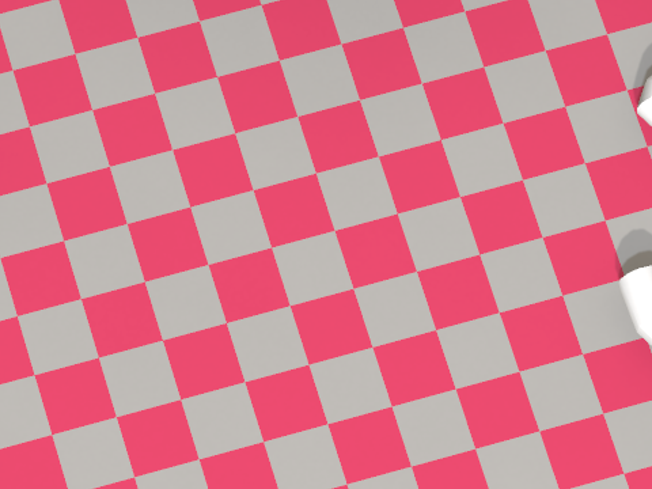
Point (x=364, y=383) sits 625 mm from the camera.
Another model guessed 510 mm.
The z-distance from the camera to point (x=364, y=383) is 625 mm.
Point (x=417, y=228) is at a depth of 635 mm.
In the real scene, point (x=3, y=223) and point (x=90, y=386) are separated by 28 mm, point to point.
